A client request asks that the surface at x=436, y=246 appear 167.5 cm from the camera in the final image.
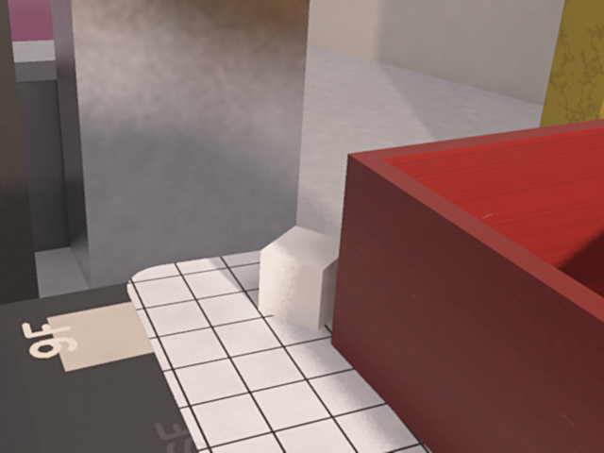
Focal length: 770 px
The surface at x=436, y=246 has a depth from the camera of 21.6 cm.
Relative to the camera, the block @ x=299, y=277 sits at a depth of 28.6 cm.
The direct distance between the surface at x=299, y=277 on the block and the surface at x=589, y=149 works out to 12.2 cm.
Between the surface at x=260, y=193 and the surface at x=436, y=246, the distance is 187.1 cm.
